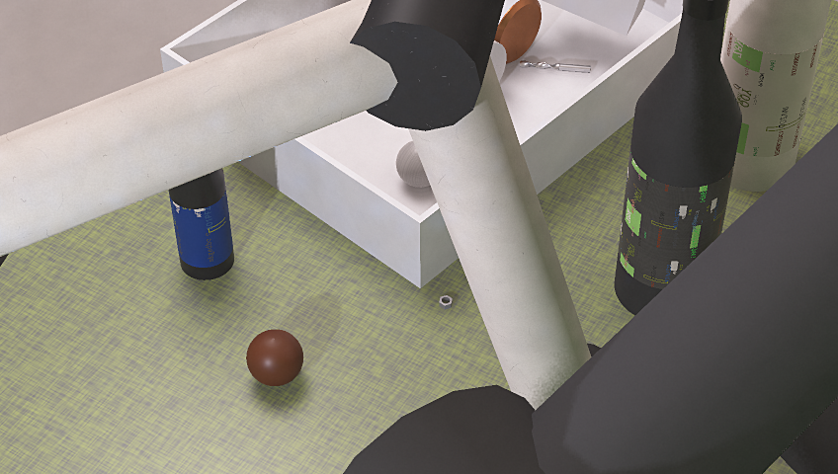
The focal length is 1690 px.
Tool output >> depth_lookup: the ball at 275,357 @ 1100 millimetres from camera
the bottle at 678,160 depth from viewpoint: 1050 millimetres.
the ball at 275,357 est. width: 37 millimetres.
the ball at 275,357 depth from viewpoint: 1100 millimetres.
